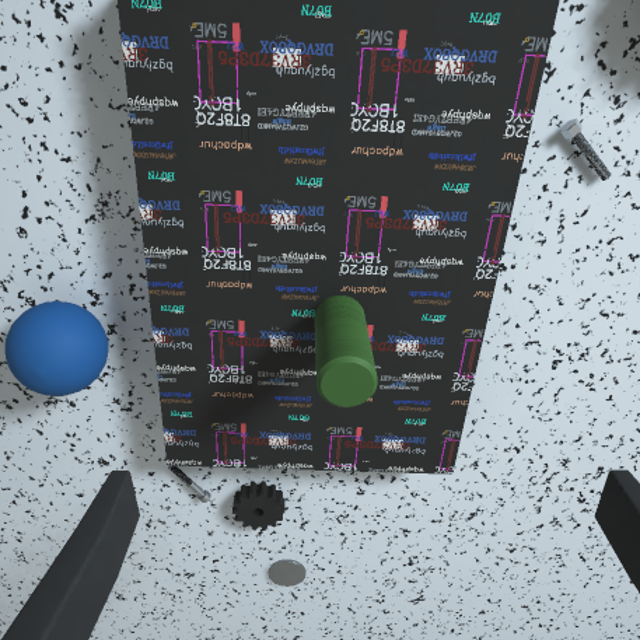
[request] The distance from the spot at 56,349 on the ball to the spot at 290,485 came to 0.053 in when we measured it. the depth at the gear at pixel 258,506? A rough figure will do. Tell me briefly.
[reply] About 12 in from the camera.
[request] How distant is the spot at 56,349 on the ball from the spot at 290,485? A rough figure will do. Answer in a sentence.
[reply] Roughly 6 in. The 0.053 in figure must have the wrong number or unit.
